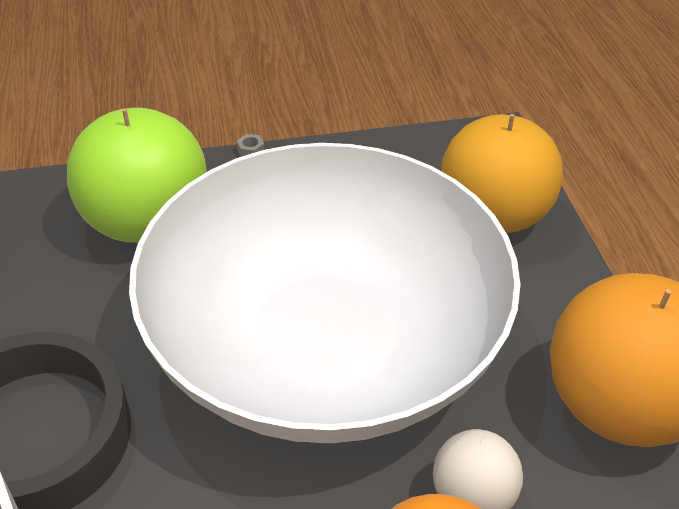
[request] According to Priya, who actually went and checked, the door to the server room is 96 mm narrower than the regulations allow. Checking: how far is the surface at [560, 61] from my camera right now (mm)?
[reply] about 1911 mm
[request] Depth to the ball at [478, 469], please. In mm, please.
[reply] about 359 mm
